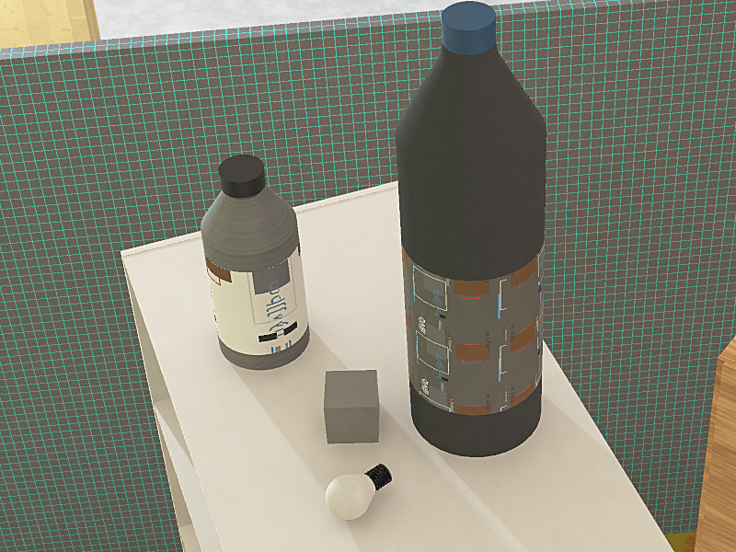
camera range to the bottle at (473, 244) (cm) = 93.6
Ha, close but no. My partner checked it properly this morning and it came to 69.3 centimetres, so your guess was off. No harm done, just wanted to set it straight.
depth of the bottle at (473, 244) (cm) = 69.3
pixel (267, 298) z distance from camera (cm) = 80.5
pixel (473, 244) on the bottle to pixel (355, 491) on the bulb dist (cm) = 13.5
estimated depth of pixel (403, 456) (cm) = 78.6
